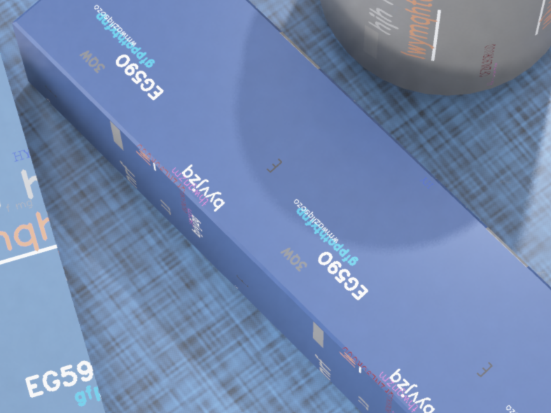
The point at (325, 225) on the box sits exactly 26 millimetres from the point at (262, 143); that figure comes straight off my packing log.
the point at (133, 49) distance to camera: 575 millimetres
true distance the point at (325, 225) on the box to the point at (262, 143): 26 millimetres
